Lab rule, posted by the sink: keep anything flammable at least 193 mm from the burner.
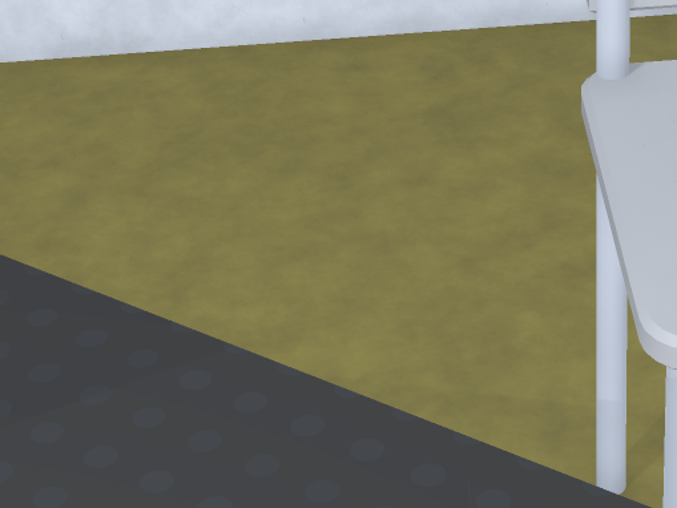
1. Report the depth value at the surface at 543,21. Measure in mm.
It's about 2787 mm away.
